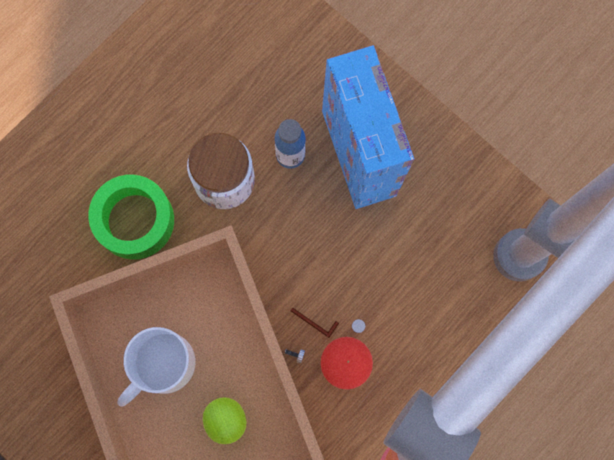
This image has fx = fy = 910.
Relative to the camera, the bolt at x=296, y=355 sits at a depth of 125.5 cm.
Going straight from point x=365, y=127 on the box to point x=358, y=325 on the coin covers 30.4 cm.
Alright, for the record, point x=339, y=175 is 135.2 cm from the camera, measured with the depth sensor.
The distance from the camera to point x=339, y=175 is 135.2 cm.
